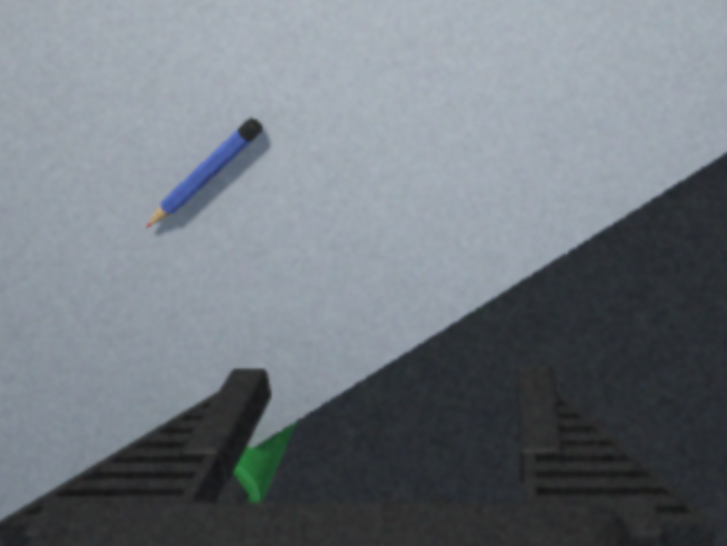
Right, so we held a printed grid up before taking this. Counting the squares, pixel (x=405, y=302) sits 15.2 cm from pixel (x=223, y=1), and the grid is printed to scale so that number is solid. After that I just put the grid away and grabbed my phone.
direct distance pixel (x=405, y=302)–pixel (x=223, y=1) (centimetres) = 15.2
